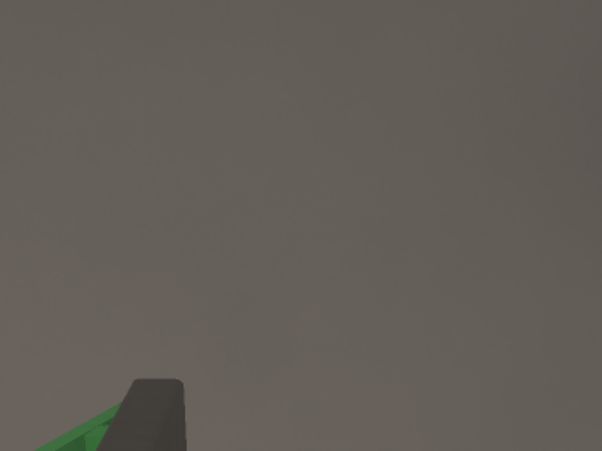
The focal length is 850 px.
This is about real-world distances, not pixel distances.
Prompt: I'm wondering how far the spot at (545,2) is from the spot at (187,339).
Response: 0.108 m

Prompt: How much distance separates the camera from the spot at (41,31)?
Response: 0.172 m

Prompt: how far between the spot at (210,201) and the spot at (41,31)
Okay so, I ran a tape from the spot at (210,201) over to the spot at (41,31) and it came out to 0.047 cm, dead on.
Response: About 0.047 m, going by the photo. Is 0.047 cm a typo?

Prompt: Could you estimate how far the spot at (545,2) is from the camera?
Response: 0.187 m

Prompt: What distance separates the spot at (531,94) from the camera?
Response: 0.186 m

